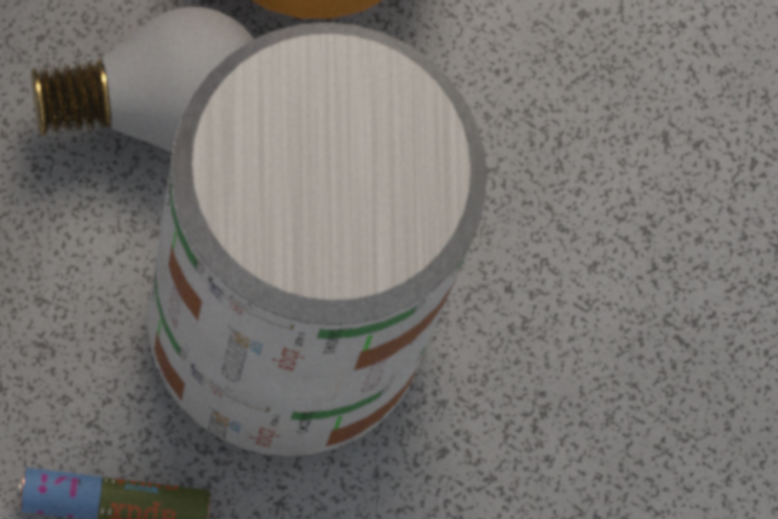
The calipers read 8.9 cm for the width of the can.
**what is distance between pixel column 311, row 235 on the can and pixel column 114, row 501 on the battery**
about 16.6 cm

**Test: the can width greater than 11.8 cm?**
no

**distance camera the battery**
about 120.5 cm

